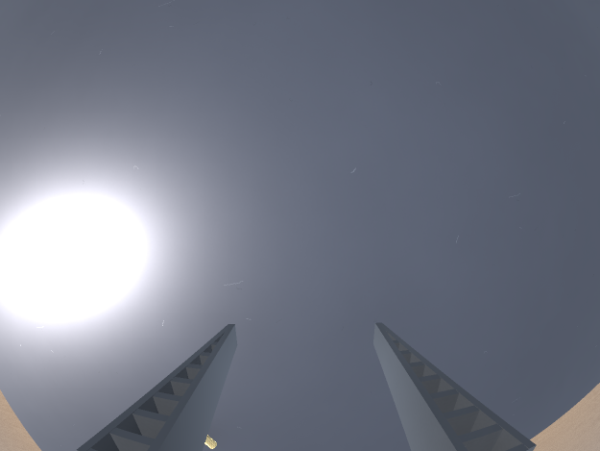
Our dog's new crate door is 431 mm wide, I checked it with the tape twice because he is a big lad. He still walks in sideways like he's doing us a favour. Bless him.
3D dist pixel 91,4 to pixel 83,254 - 163 mm
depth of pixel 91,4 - 111 mm
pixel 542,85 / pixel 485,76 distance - 54 mm
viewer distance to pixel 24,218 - 126 mm
